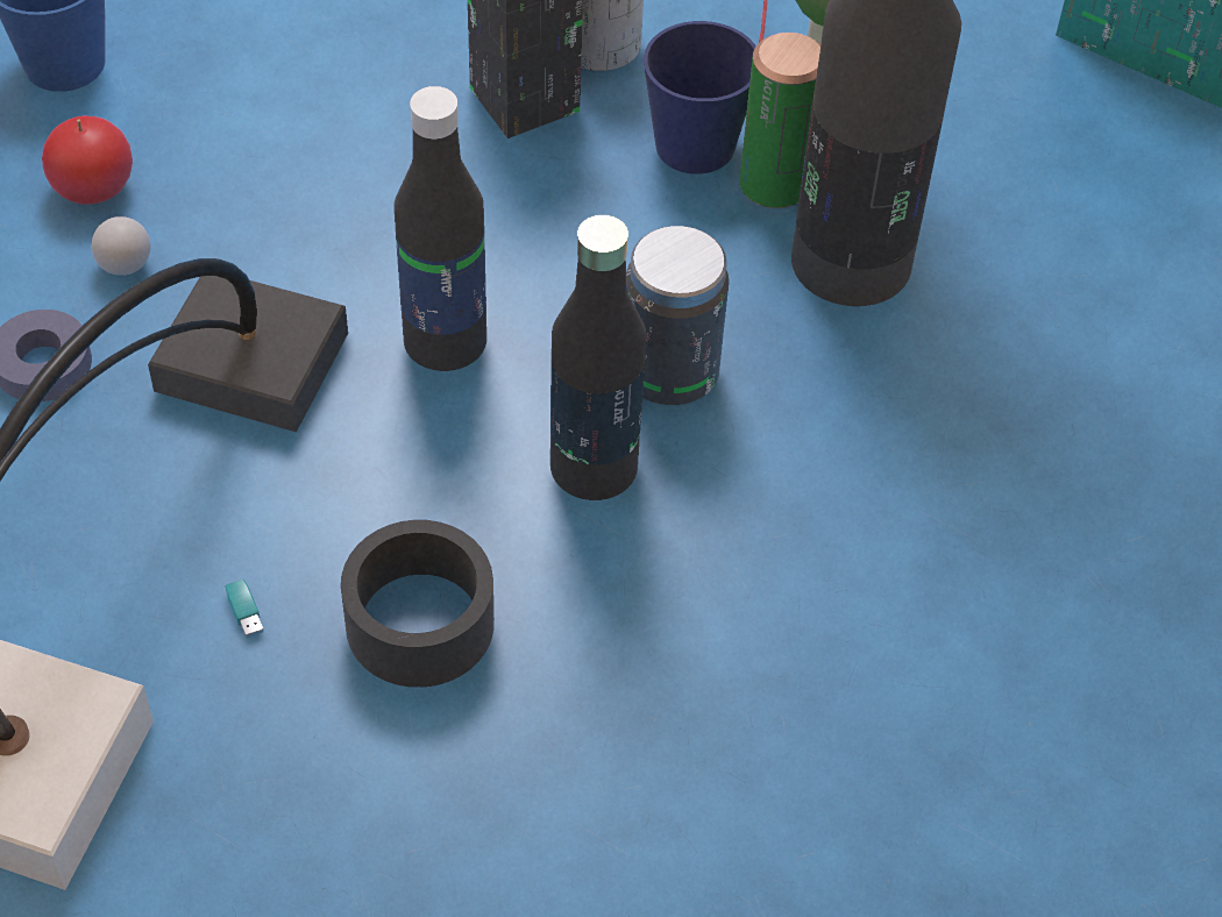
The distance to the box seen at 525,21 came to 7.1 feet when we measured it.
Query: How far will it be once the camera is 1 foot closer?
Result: 6.1 feet
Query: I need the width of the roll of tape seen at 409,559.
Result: ~0.4 feet
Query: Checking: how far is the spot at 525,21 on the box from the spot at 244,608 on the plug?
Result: ~2.2 feet
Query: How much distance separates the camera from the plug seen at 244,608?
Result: ~6.3 feet
